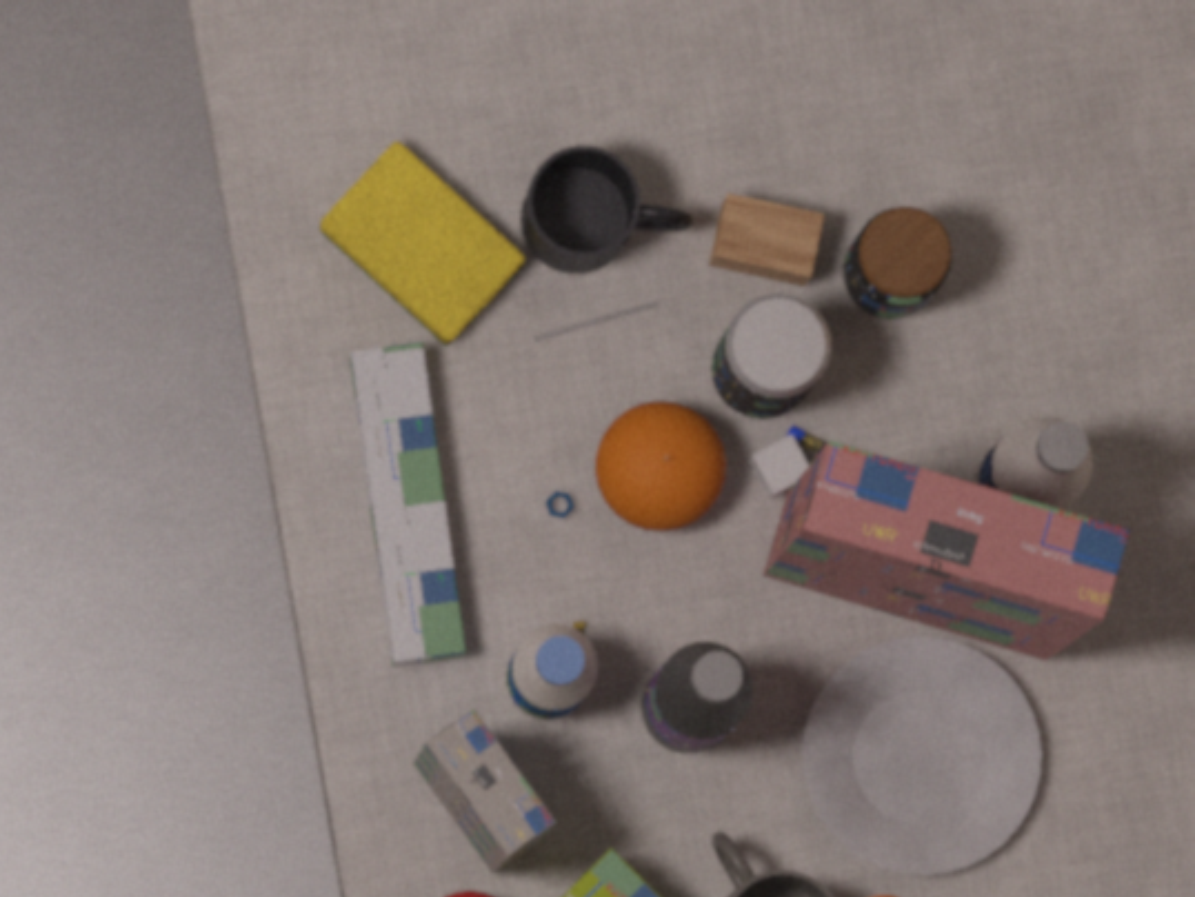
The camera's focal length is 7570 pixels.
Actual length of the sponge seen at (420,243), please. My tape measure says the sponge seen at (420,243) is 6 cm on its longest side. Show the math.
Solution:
Physical size = 6.0 cm (your figure)
There's nothing to calculate: the length is 6.0 cm.
